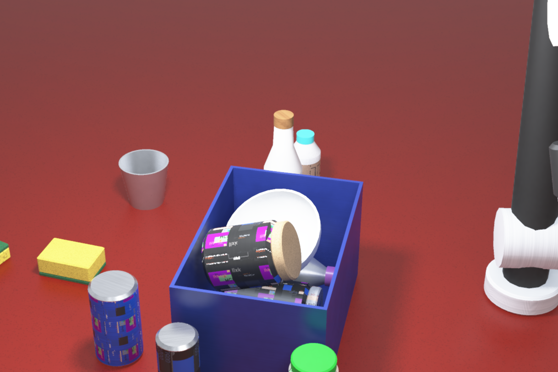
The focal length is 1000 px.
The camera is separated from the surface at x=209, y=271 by 1.3 metres.
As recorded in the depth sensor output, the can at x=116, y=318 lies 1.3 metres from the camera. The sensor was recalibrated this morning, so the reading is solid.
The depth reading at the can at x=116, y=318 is 1.3 metres.
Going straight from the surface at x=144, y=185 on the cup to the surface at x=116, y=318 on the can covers 0.38 metres.
